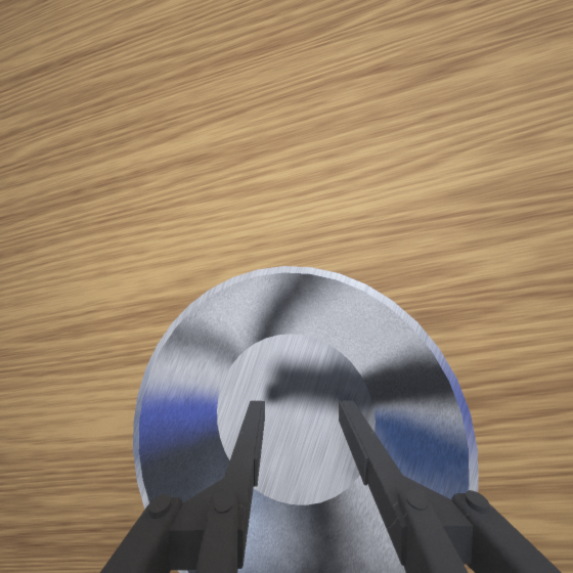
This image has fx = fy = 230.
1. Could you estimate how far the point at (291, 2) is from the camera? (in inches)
Around 6.2 inches
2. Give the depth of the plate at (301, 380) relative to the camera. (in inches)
Around 4.7 inches
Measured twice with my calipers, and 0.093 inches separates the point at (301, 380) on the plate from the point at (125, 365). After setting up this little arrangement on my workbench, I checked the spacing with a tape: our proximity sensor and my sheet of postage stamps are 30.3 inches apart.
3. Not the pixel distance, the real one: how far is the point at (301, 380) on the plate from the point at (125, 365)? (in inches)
Roughly 4.2 inches. The 0.093 inches figure must have the wrong number or unit.
